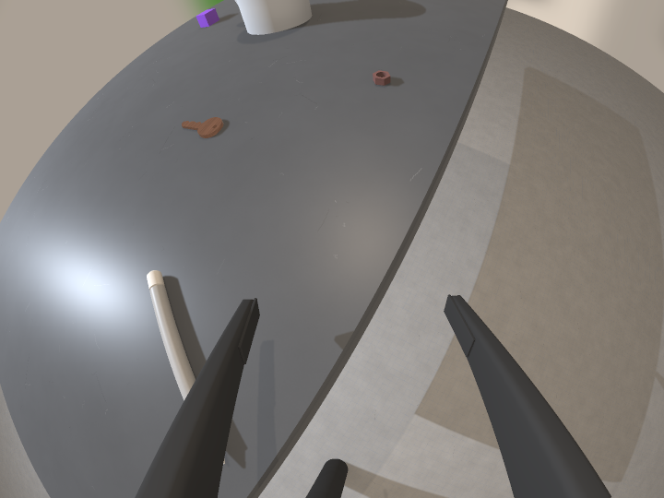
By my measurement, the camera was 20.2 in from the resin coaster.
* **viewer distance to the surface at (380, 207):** 6 in
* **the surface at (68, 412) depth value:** 4.7 in
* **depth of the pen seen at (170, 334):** 5 in
